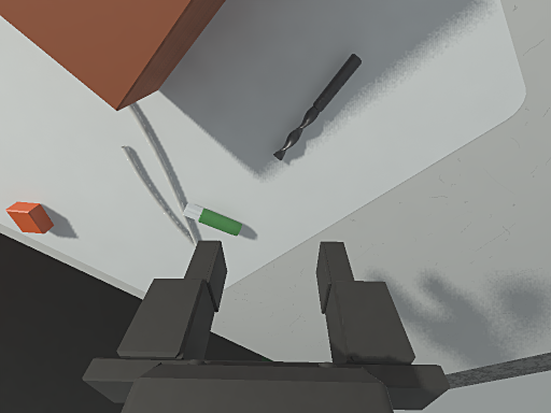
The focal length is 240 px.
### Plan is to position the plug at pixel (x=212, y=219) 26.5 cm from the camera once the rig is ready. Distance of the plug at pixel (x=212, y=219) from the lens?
About 22.4 cm

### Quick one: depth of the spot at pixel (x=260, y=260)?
About 27.6 cm

